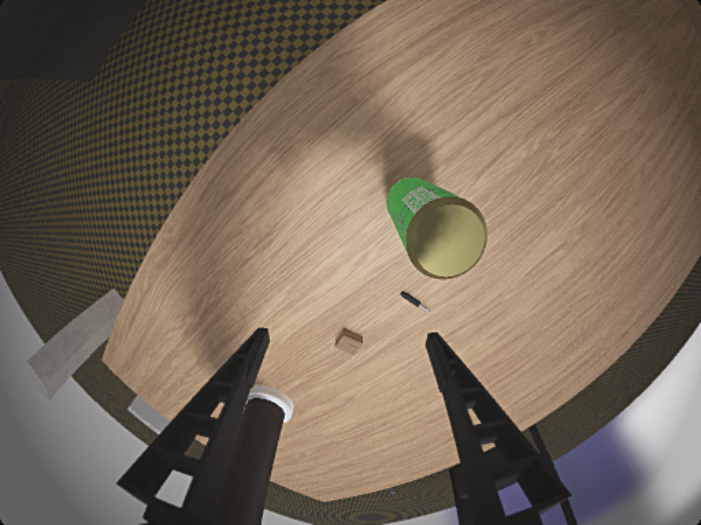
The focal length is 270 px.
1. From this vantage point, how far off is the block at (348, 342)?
32.9 centimeters
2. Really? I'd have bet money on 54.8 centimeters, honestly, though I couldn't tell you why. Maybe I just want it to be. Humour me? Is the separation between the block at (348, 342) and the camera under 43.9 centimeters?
yes
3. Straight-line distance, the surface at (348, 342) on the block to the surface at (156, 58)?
163.9 centimeters
